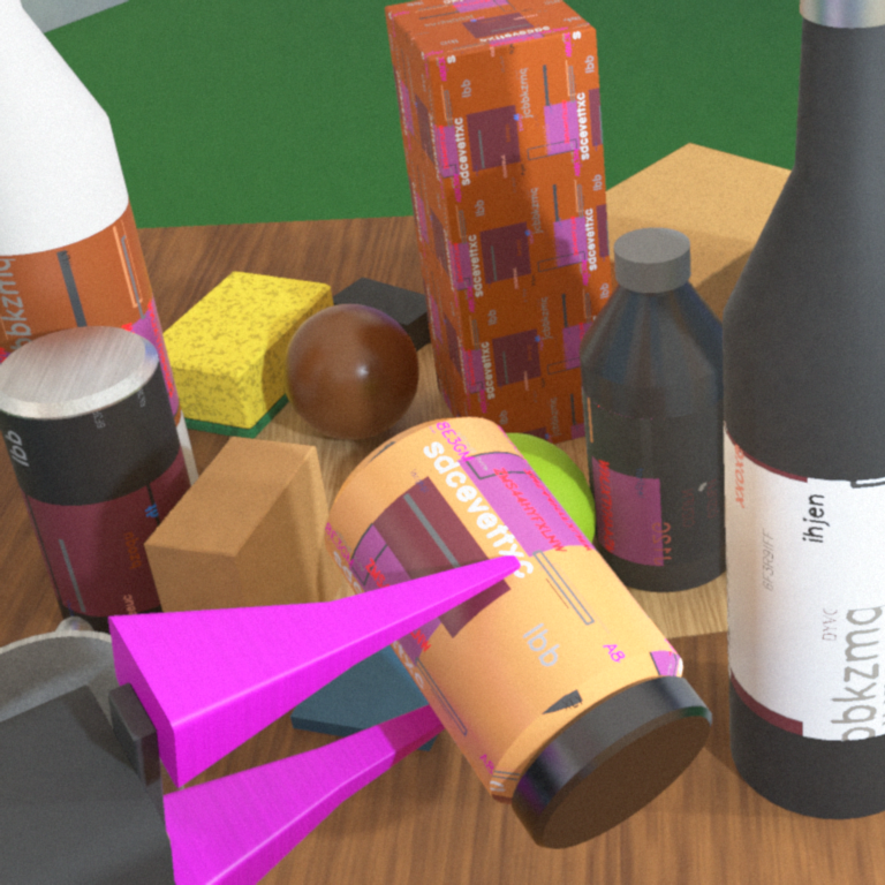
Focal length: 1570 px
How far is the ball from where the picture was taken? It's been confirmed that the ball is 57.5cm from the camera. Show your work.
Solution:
Depth ≈ 57.5 cm (from the question)
No estimate is needed, so the answer is 57.5 cm.
